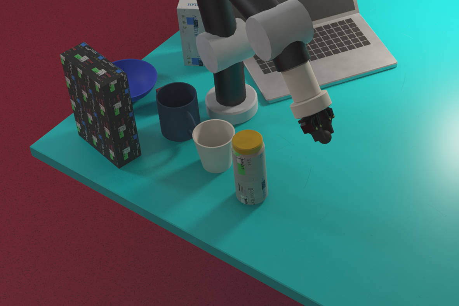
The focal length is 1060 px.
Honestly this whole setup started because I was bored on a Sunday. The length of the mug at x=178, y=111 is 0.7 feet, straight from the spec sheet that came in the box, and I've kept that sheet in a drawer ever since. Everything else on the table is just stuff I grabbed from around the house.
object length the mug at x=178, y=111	0.7 feet
